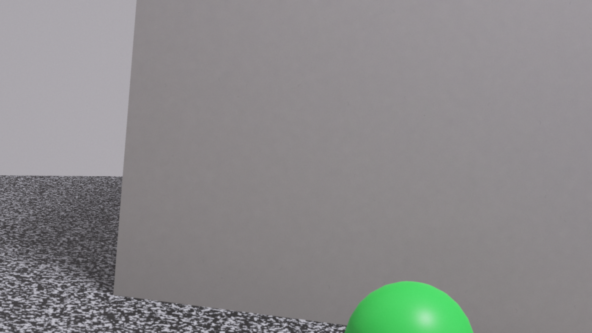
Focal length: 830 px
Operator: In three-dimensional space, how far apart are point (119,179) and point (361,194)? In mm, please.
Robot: 623 mm
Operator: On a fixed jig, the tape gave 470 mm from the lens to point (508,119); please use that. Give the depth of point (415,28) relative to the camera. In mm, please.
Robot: 472 mm
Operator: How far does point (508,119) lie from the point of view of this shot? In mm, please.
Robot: 470 mm
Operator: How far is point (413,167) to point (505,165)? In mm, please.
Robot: 52 mm
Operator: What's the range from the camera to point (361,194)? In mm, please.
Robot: 484 mm
